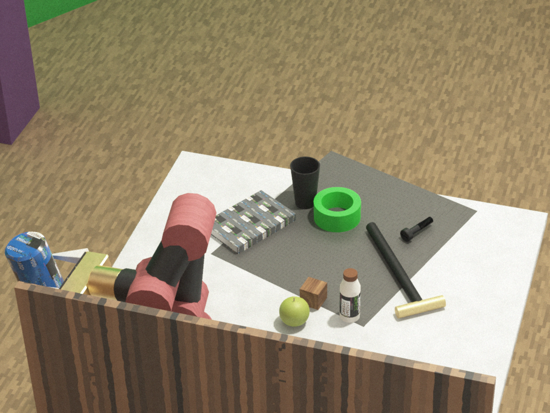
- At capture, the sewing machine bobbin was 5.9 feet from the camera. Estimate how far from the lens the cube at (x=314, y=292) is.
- 10.2 feet
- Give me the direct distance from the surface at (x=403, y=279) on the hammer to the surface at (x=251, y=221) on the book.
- 1.3 feet
